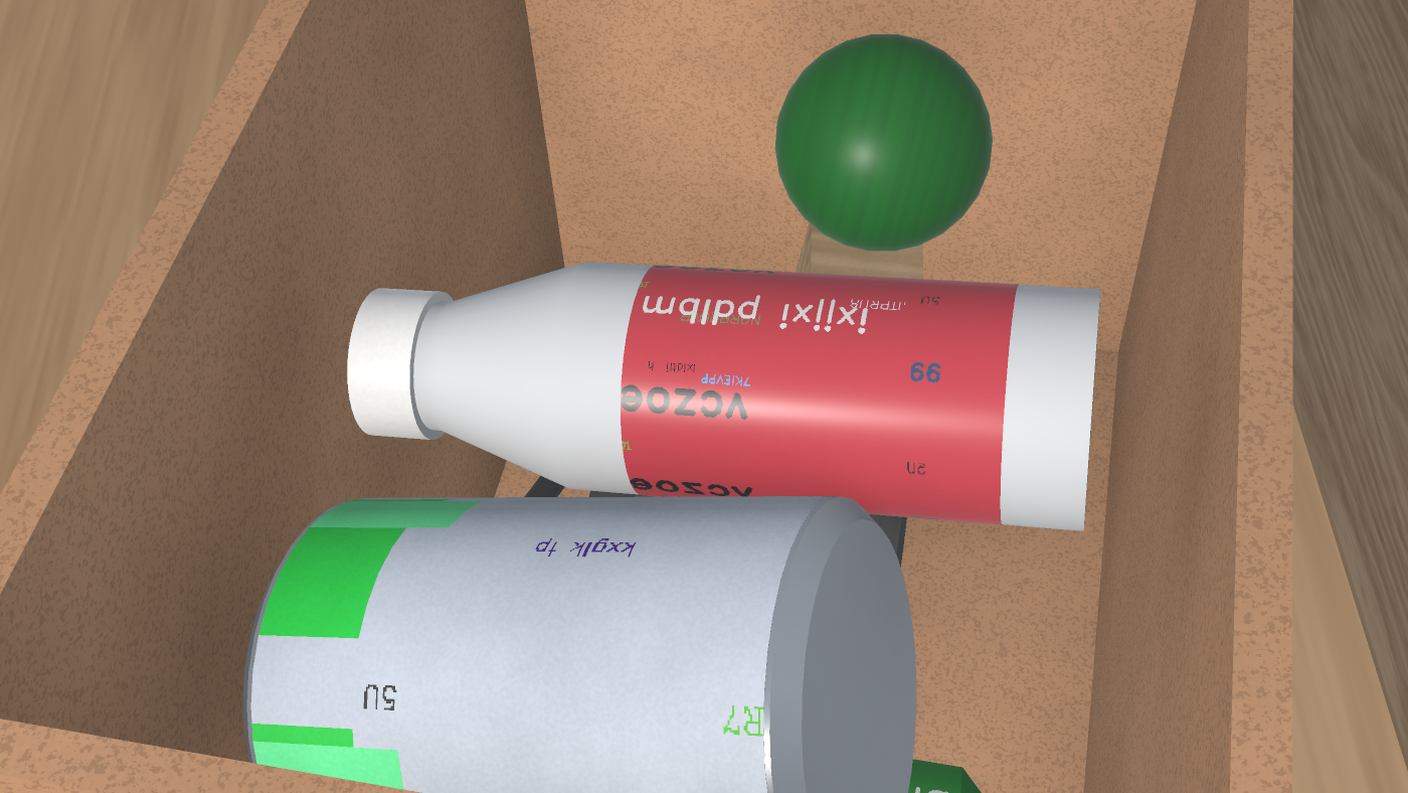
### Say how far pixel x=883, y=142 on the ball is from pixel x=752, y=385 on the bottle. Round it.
0.14 m

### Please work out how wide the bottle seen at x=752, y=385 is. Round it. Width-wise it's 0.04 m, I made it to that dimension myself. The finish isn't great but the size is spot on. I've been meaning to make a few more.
0.04 m

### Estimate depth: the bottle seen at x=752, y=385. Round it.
0.3 m

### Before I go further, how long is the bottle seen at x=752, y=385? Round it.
0.13 m

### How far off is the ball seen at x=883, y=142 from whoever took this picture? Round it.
0.41 m

